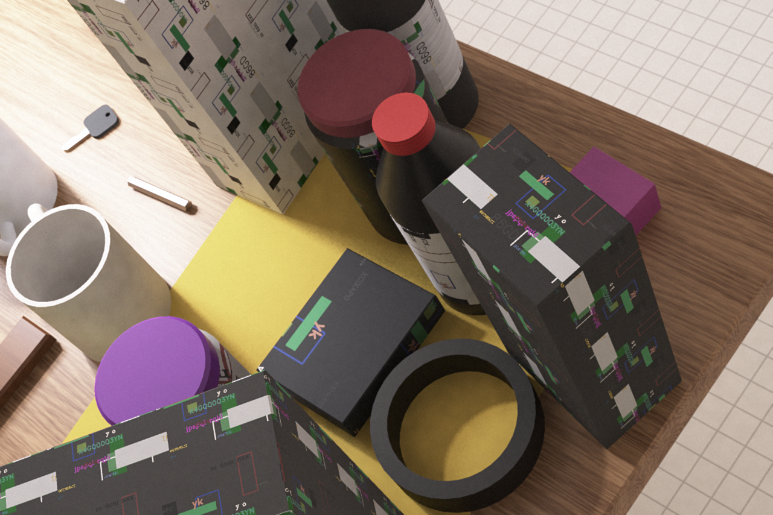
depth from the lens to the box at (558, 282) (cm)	58
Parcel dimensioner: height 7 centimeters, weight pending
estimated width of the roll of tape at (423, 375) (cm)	9
